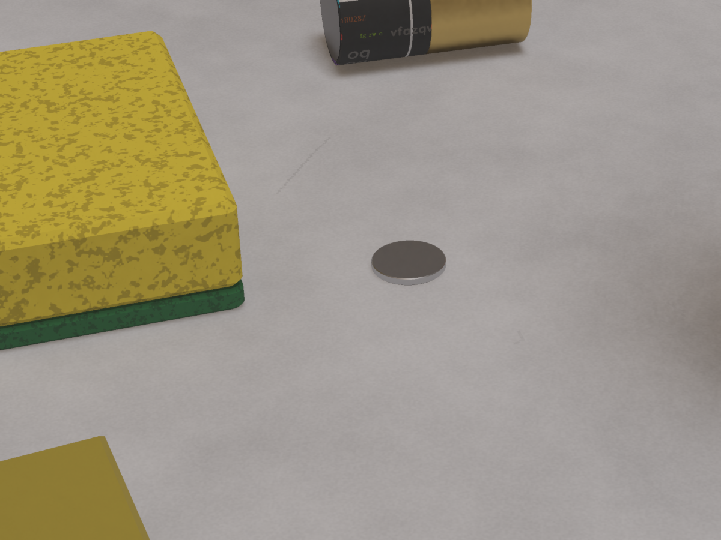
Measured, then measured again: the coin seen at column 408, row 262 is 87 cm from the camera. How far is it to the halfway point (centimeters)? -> It works out to 43.5 cm.
